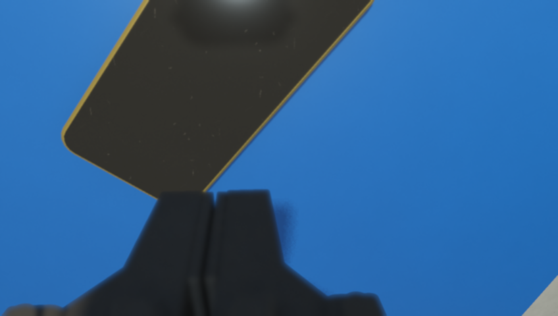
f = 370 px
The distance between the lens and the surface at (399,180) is 22.1 centimetres.
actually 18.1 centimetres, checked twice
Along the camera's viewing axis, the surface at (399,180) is 18.1 centimetres out.
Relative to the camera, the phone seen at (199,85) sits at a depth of 14.1 centimetres.
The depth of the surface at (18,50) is 13.6 centimetres.
